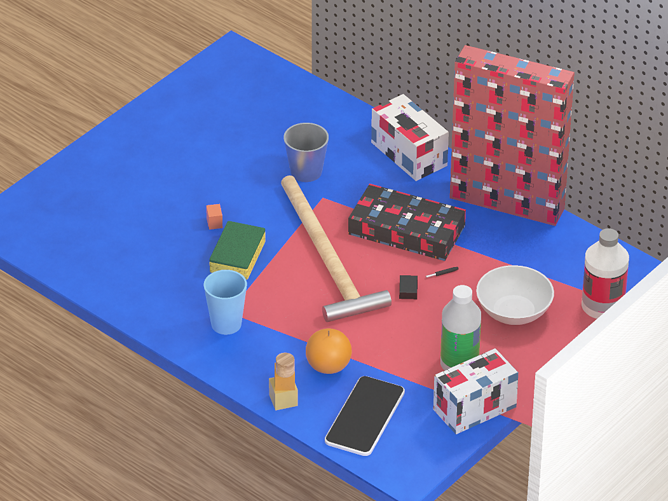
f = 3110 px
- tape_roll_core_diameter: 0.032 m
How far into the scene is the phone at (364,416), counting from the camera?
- The camera sees the phone at (364,416) at a depth of 4.85 m.
